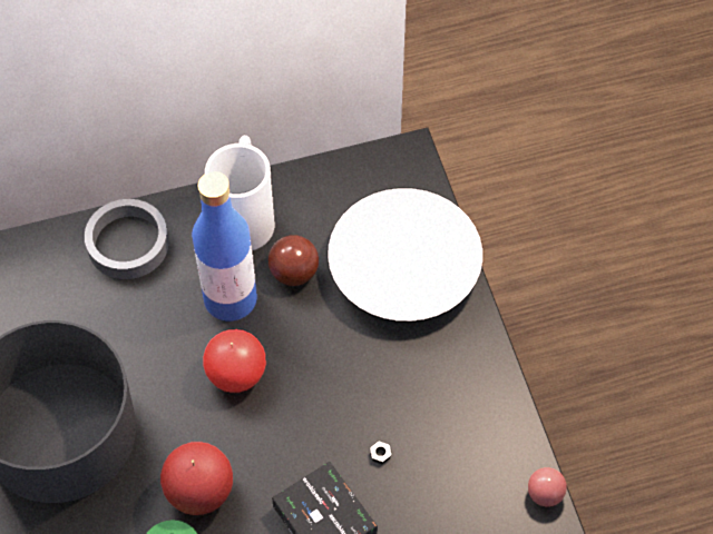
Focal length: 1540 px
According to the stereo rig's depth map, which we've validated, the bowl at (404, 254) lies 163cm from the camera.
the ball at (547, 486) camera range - 146cm
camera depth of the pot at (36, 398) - 154cm
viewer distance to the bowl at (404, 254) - 163cm
